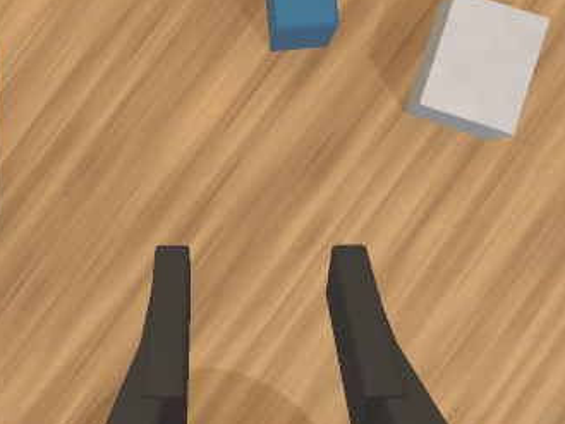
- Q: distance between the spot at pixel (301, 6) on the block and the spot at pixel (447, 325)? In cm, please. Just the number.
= 14.4
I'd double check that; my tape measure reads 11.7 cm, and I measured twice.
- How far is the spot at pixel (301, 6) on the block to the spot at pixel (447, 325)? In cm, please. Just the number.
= 11.7
